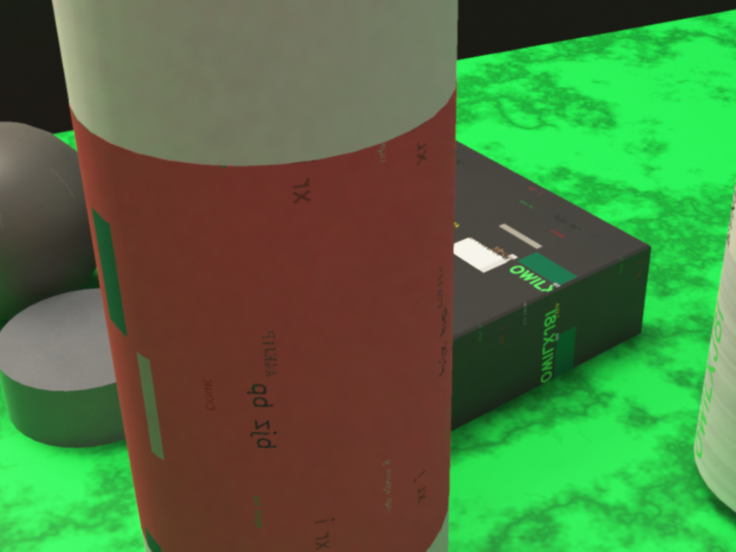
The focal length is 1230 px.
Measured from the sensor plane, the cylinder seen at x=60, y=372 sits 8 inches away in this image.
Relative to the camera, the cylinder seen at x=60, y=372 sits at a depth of 8 inches.
